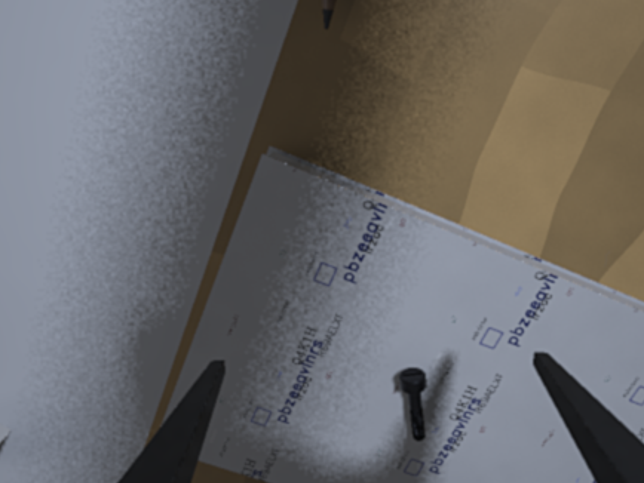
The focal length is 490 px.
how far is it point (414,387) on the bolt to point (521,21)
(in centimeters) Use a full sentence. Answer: Taking depth into account, point (414,387) on the bolt and point (521,21) are 15 cm apart.
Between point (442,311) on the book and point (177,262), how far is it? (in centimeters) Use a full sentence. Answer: A string stretched from point (442,311) on the book to point (177,262) would measure 11.7 cm.
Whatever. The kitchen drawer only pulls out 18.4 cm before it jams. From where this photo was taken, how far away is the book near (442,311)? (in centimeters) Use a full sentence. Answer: The book near (442,311) is at a depth of 20.1 cm.
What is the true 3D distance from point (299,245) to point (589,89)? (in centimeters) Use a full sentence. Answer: A straight line from point (299,245) to point (589,89) would be 13 cm long.
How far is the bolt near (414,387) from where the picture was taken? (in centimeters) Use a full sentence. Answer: The z-distance from the camera to the bolt near (414,387) is 20.2 cm.
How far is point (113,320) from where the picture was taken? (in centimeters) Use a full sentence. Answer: Relative to the camera, point (113,320) sits at a depth of 23.3 cm.
